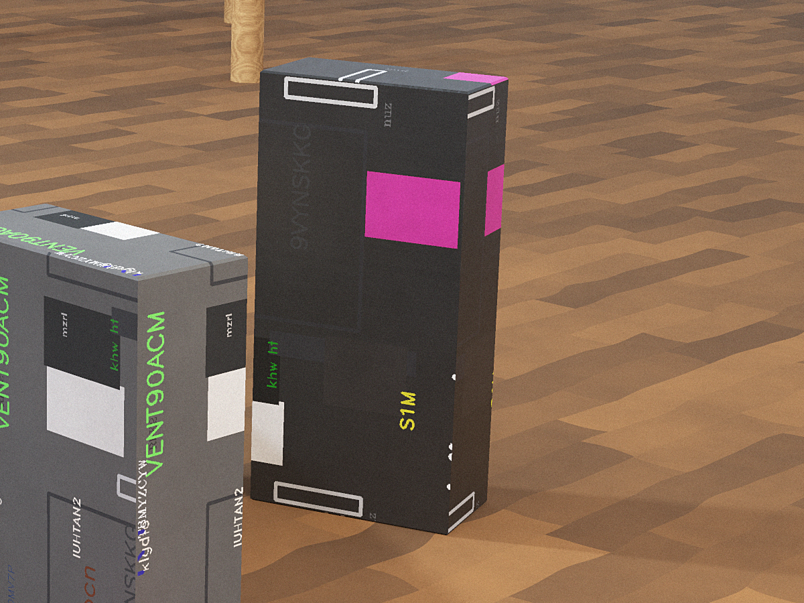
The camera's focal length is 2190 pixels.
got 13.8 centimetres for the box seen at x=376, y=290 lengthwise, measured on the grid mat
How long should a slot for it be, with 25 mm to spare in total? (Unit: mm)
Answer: That comes to 163 mm.
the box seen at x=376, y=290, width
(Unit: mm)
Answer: 73 mm wide.
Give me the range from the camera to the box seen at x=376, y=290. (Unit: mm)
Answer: The depth is 650 mm.
